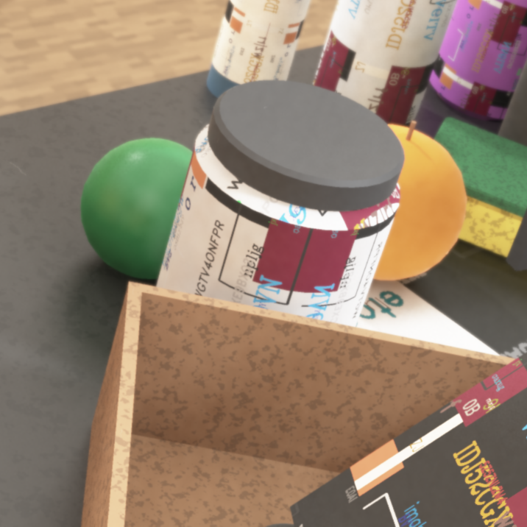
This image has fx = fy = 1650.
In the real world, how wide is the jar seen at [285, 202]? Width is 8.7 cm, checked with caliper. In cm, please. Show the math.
Physical span = 8.7 cm (as stated)
Answer: 8.7 cm
